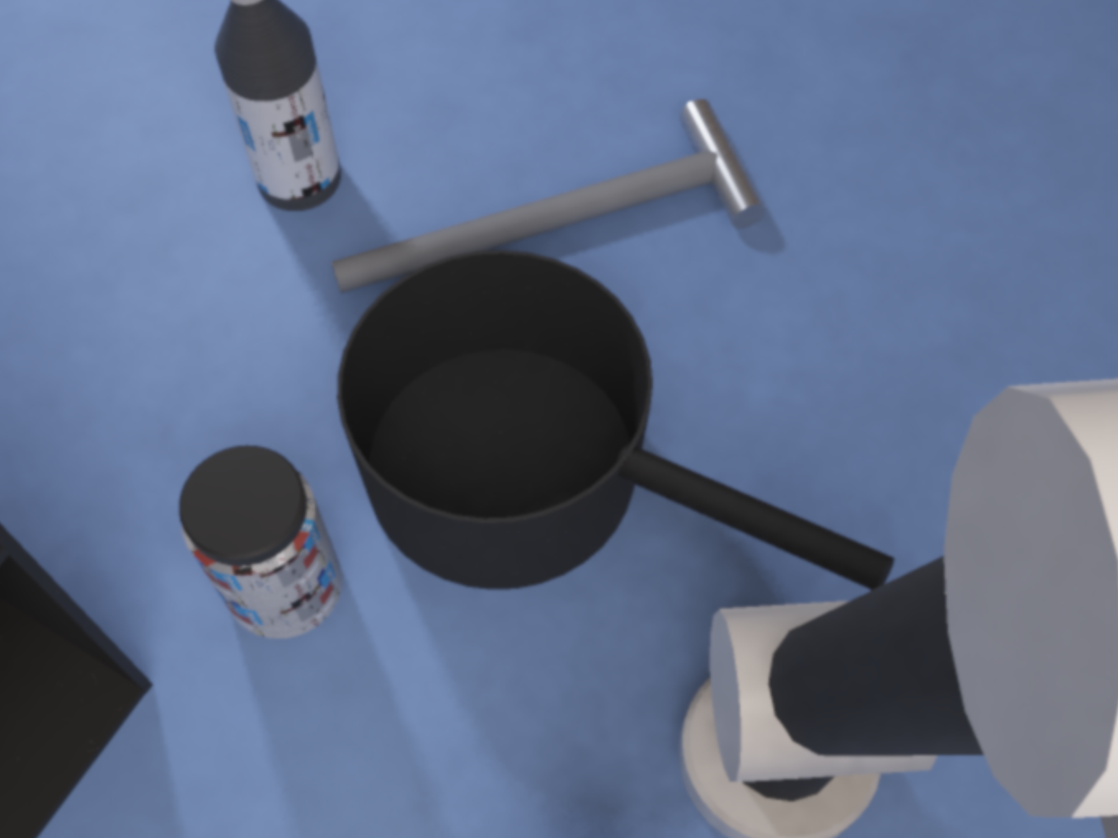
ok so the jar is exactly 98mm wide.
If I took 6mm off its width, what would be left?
92mm
